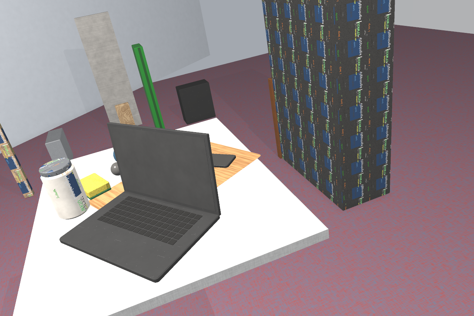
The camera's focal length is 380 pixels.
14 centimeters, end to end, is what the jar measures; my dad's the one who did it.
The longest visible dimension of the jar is 14 centimeters.
